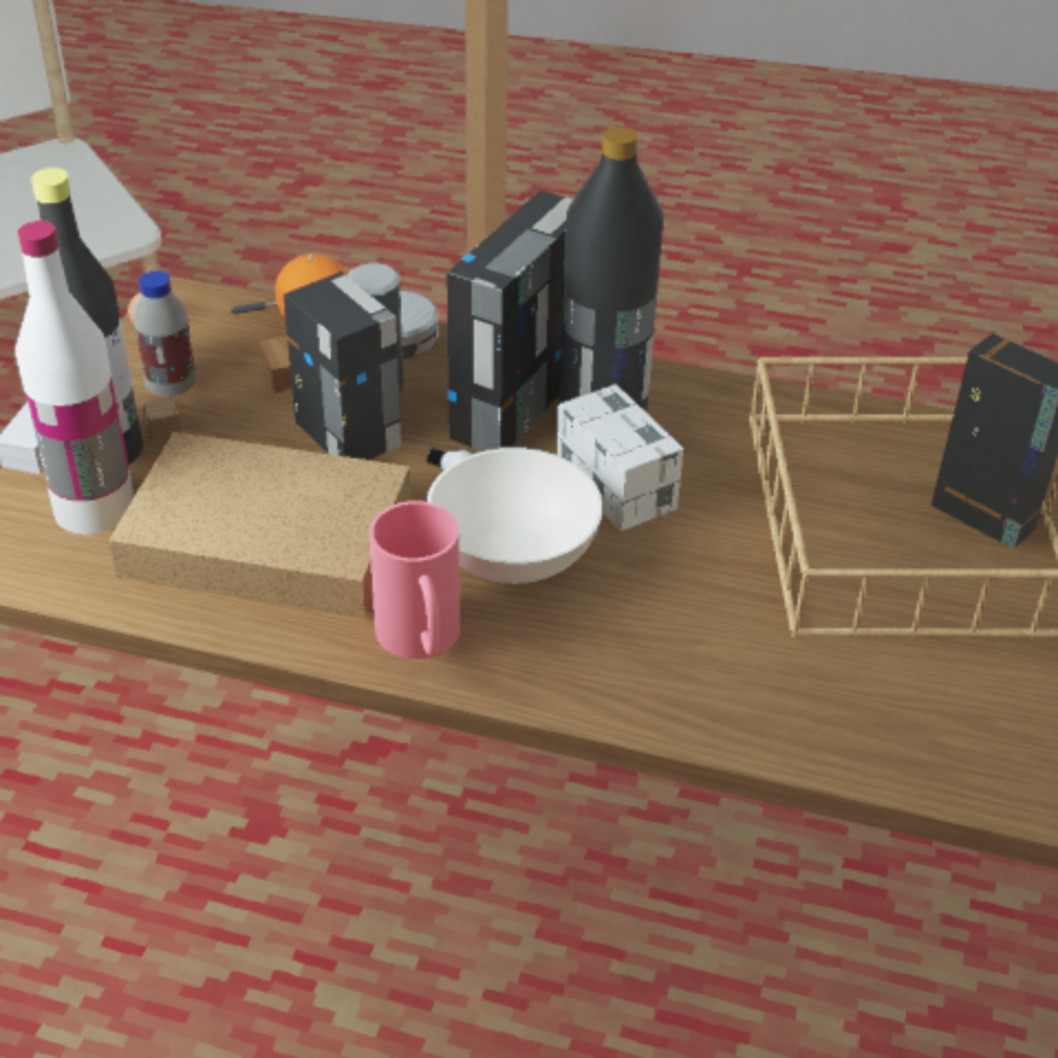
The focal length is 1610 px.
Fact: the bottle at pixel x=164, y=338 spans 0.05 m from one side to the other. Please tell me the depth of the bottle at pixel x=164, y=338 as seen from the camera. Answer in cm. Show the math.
Real span ≈ 5.0 cm (your figure)
Edge pixels: (136, 337), (189, 329)
Span in pixels = sqrt((189 - 136)^2 + (337 - 329)^2) = 54 px
Depth = focal length * real span / span in pixels = 1610 * 5.0 / 54 = 149.1 cm
